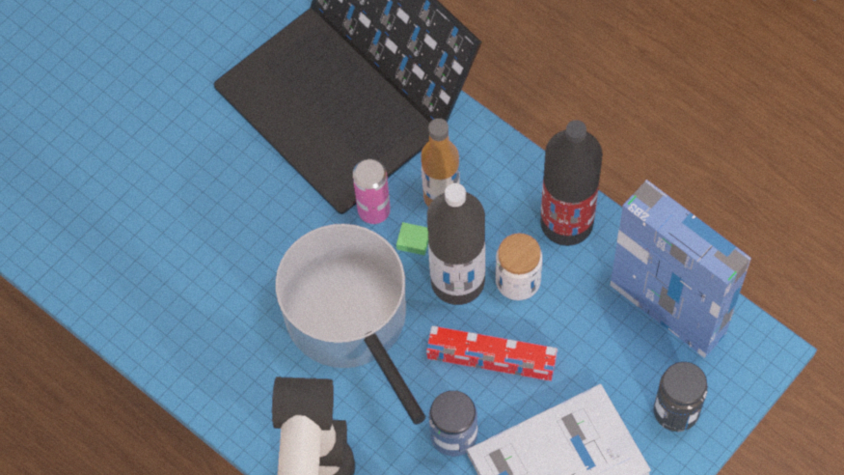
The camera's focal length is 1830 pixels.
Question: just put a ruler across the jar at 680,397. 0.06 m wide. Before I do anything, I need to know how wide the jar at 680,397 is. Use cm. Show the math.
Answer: True size = 6.0 cm (from the question)
So the width is 6.0 cm.
